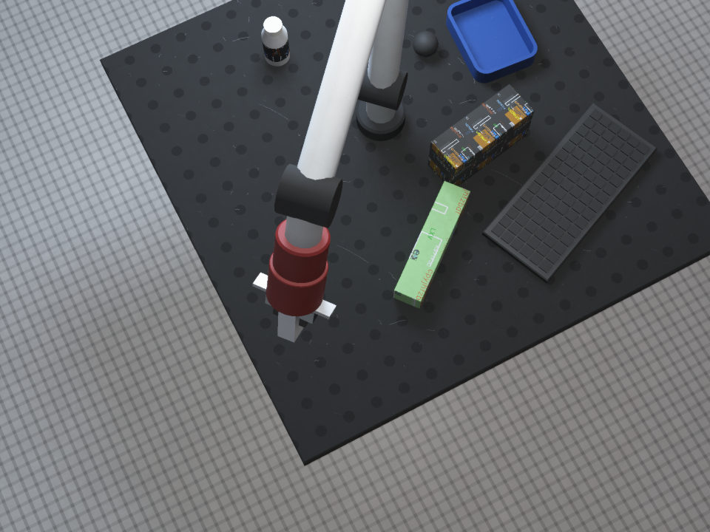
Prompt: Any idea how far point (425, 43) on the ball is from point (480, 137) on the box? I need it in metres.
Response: 0.22 m

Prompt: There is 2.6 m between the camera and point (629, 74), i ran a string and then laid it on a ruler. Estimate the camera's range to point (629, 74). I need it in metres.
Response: 2.6 m

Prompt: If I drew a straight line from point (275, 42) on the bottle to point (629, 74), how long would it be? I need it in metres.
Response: 1.14 m

